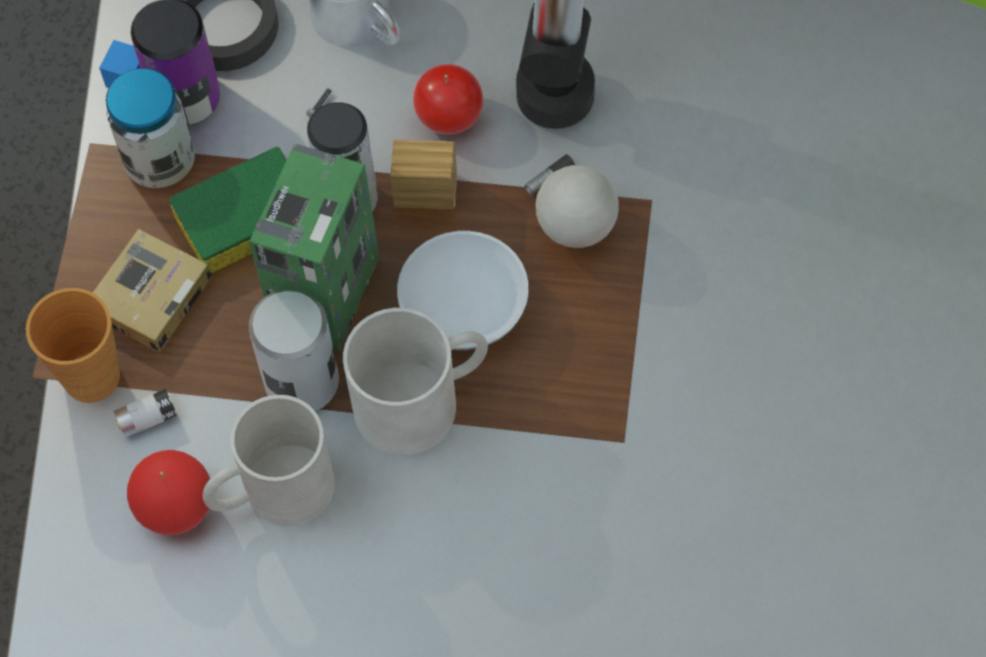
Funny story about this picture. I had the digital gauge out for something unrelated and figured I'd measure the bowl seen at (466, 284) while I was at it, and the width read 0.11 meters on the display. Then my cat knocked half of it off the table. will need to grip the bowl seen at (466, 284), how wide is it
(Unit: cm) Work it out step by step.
Physical size = 11.0 cm, as given
No estimate is needed, so the answer is 11.0 cm.
